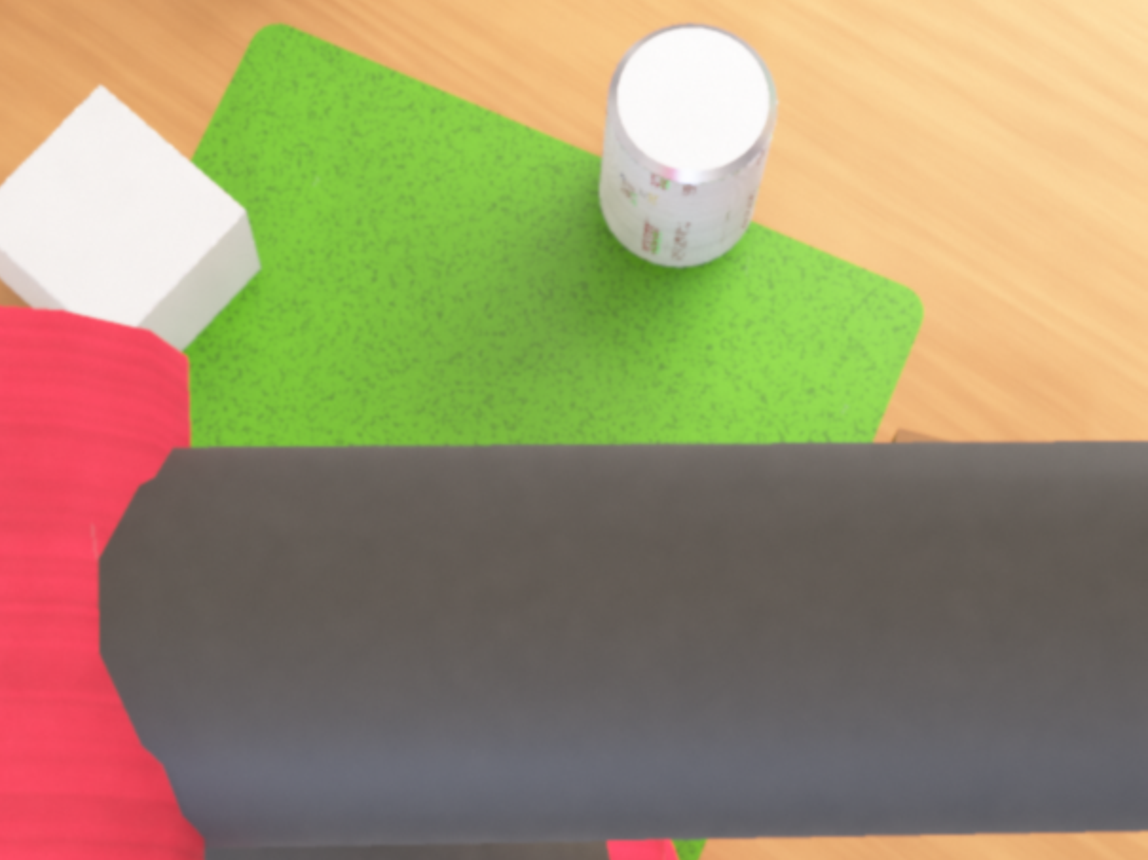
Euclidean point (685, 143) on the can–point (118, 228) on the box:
23 cm
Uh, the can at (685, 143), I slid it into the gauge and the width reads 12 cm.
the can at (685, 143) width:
12 cm
